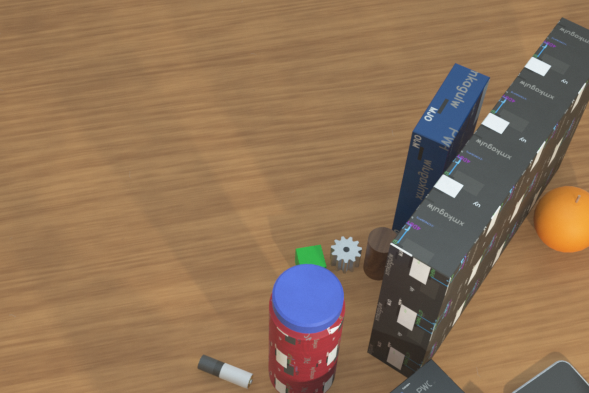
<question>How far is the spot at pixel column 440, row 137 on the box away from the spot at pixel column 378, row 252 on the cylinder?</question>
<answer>0.14 m</answer>
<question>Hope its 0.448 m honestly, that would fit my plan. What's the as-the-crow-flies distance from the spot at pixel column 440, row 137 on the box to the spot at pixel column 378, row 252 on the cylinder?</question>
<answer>0.14 m</answer>
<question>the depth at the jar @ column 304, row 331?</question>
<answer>0.716 m</answer>
